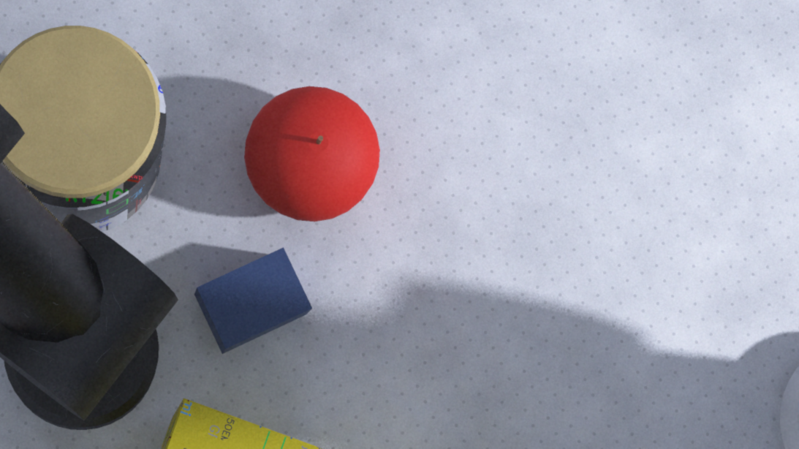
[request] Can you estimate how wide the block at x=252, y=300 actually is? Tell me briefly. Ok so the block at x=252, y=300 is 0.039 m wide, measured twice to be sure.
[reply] For the block at x=252, y=300, the width is 0.039 m.
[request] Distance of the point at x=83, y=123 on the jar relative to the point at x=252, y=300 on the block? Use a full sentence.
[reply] The segment joining the point at x=252, y=300 on the block and the point at x=83, y=123 on the jar has a length of 0.156 m.
